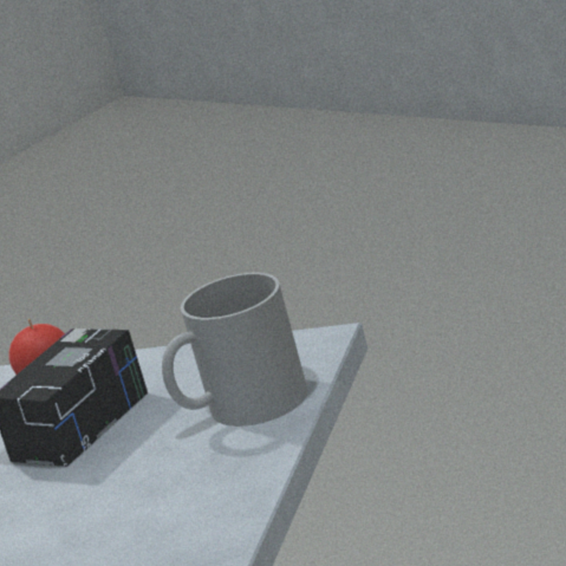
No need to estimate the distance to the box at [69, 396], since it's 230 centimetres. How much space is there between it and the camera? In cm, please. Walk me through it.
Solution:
Distance from the camera = 230.0 cm (your figure)
Answer: 230.0 cm
